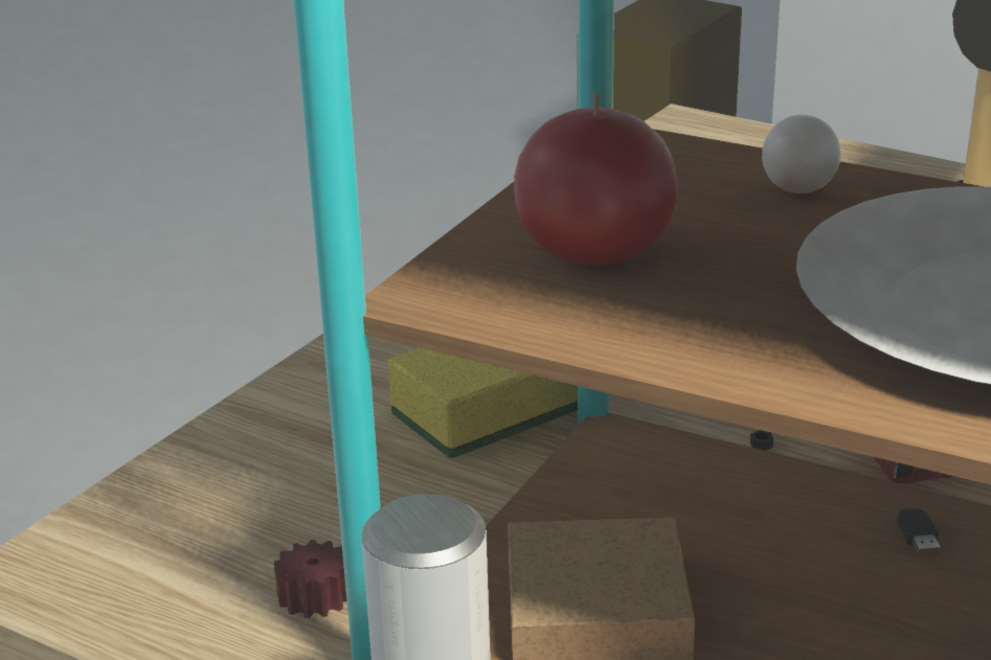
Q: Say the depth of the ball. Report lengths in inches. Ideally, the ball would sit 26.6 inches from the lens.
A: 32.1
